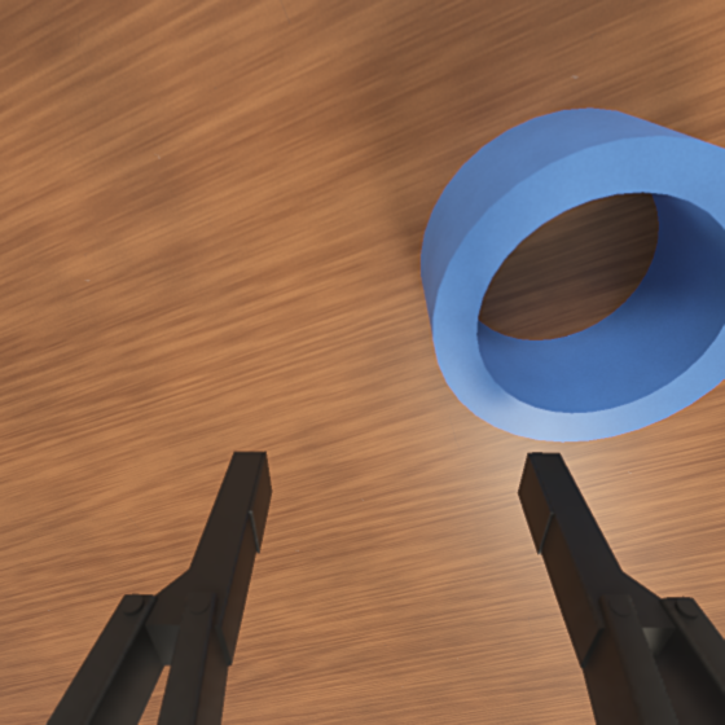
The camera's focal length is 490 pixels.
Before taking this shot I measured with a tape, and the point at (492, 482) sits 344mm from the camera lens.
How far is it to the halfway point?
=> It works out to 172mm.
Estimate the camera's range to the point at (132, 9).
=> 195mm from the camera.
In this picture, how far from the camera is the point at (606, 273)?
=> 254mm from the camera.
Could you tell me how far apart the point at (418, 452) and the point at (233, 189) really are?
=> 197mm
